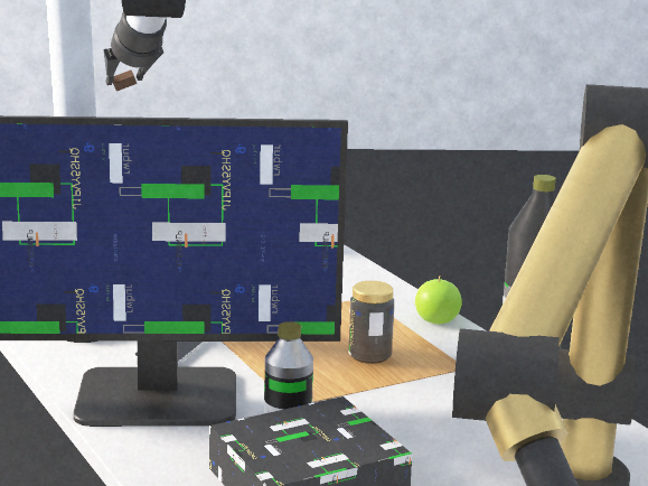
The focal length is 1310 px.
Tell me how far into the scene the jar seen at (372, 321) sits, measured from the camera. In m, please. 1.93m
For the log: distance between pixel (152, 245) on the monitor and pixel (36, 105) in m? 3.91m
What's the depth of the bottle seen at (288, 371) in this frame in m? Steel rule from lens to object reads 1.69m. 1.69m
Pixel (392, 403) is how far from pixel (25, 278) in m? 0.53m
